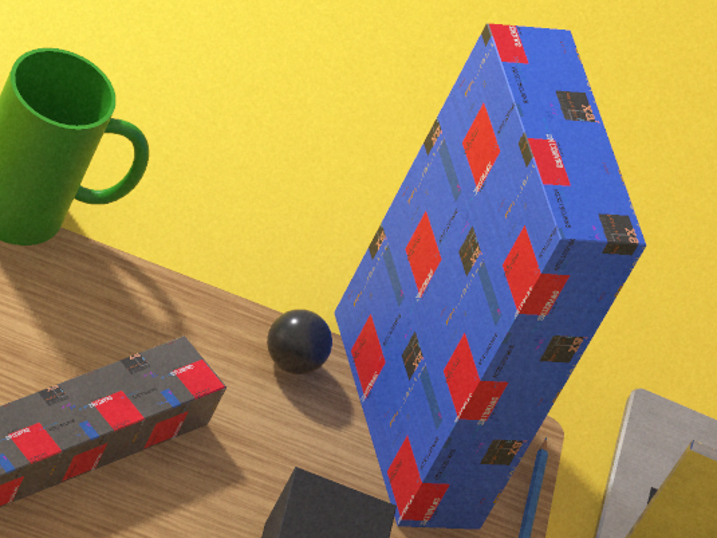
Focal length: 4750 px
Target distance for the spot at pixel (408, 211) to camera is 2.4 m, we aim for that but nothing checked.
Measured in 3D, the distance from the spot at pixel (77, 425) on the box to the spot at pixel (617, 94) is 0.62 m.
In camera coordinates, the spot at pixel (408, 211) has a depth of 3.06 m.
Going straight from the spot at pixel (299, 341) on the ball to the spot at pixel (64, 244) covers 0.17 m.
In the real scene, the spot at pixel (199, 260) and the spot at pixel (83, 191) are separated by 0.1 m, point to point.
